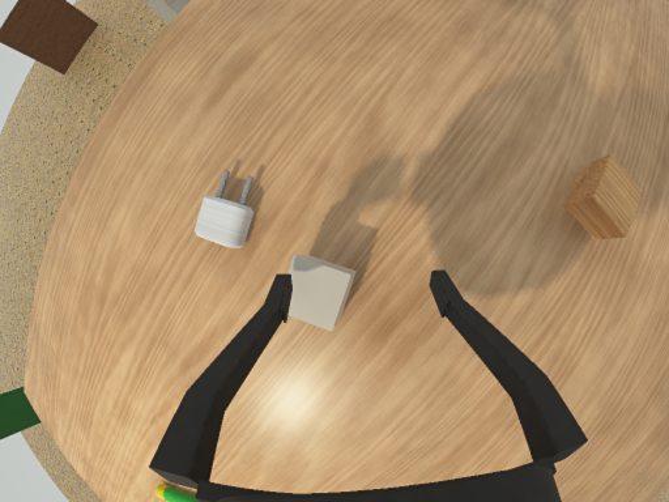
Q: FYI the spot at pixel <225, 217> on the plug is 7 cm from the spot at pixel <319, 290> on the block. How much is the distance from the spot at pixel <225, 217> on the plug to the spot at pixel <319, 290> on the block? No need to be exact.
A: 7 cm
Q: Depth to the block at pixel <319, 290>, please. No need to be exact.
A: 14 cm
